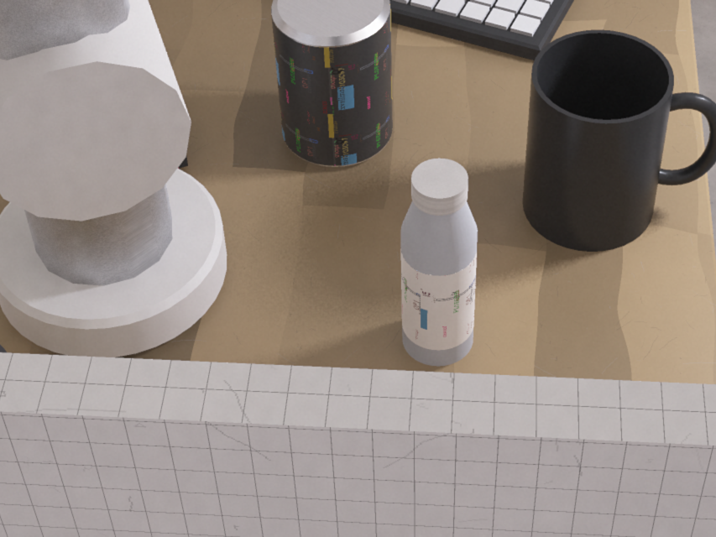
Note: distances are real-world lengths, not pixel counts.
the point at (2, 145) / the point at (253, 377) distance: 0.405 metres.
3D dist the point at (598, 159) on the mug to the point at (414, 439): 0.518 metres.
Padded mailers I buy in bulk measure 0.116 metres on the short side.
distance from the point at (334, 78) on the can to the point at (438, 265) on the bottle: 0.174 metres.
